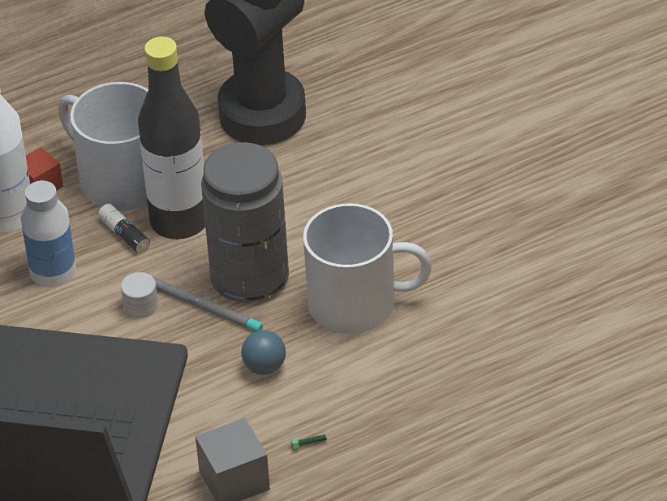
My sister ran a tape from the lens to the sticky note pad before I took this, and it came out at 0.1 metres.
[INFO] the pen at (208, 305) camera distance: 2.7 metres
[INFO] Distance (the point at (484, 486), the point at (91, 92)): 0.6 metres
